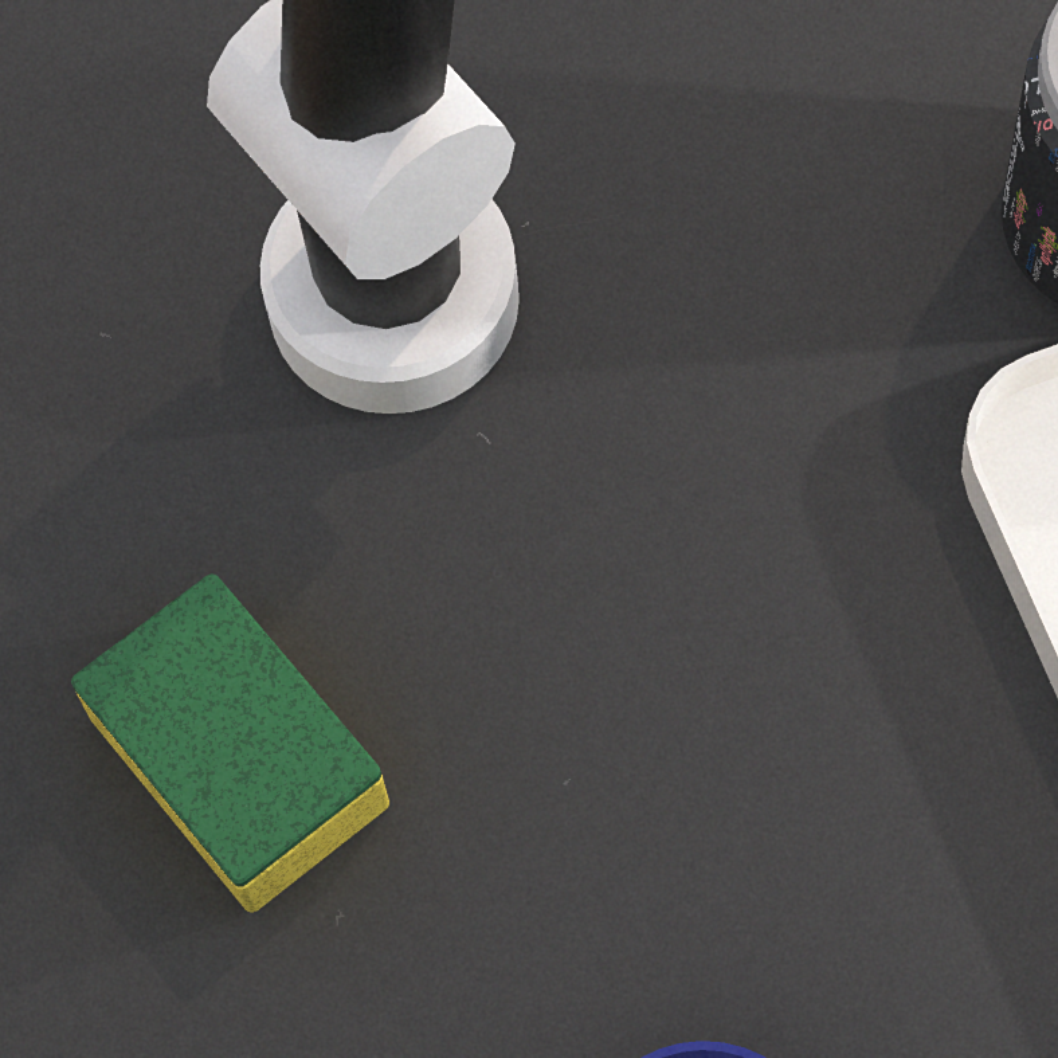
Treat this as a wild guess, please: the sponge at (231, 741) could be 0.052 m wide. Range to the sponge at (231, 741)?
1.107 m from the camera.
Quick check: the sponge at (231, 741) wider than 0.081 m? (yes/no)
no
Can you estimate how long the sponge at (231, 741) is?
About 0.1 m.
